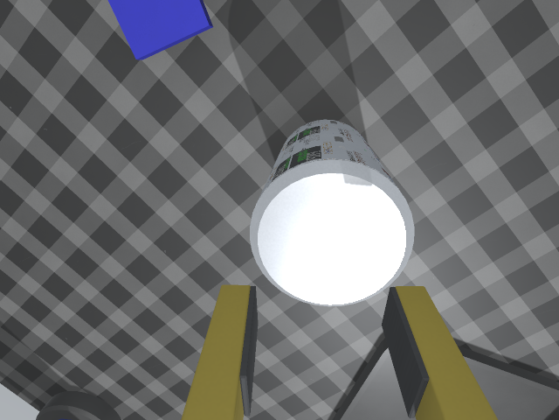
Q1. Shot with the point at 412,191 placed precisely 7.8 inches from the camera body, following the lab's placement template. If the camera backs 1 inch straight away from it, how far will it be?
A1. 8.8 inches

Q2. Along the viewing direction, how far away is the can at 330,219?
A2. 4.1 inches

